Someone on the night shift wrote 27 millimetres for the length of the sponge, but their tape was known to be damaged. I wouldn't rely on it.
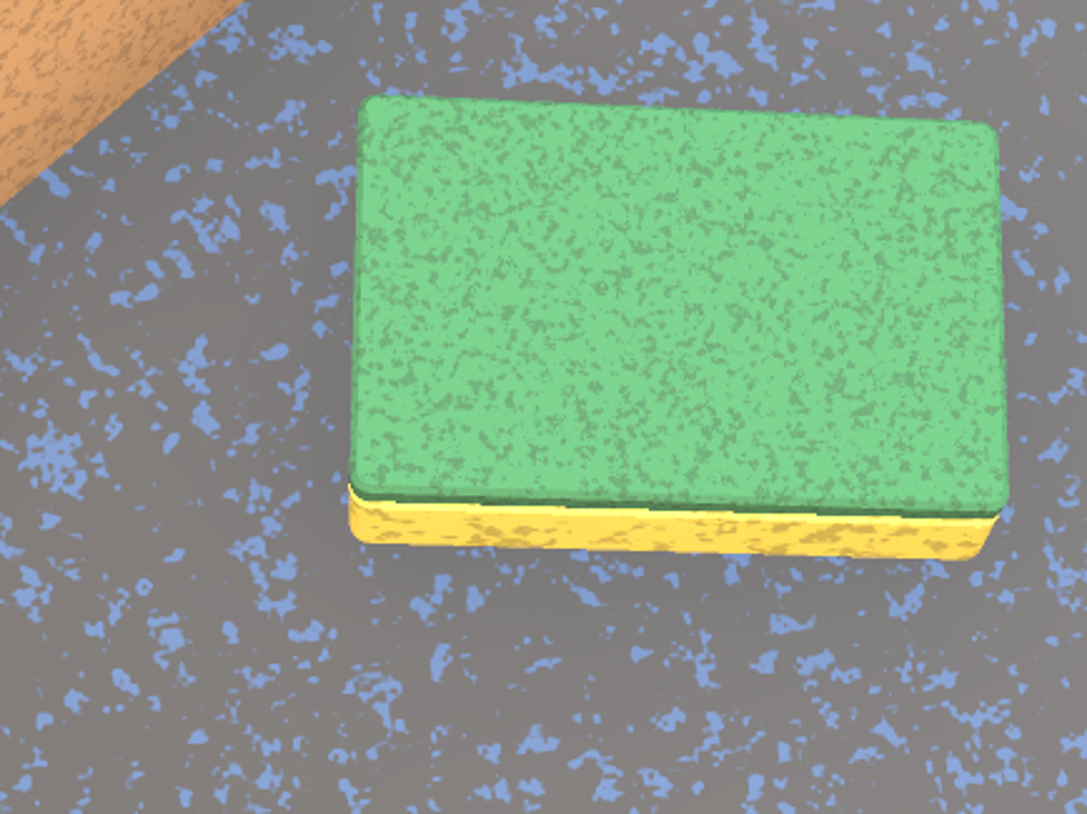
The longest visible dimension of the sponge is 98 millimetres.
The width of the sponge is 67 millimetres.
